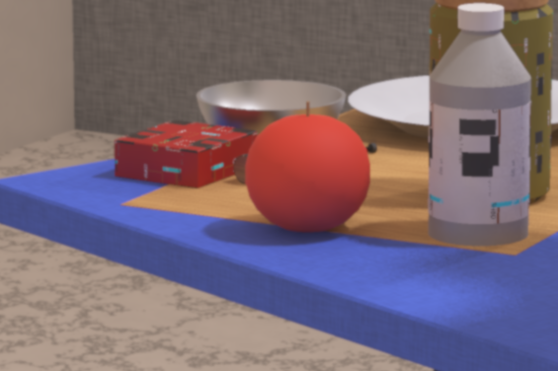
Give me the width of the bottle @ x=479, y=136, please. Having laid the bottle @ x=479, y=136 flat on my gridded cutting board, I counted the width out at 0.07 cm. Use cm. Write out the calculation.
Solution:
0.07 cm can't be right, so I'll go by the picture.
Distance from the camera ≈ 203.6 cm
Endpoints: (428, 124), (529, 125)
Size in the image = √((529 - 428)² + (125 - 124)²) = 101 px
Focal length ≈ 3090 px
True size = distance from the camera · size in the image / focal length = 203.6 · 101 / 3090 = 6.7 cm
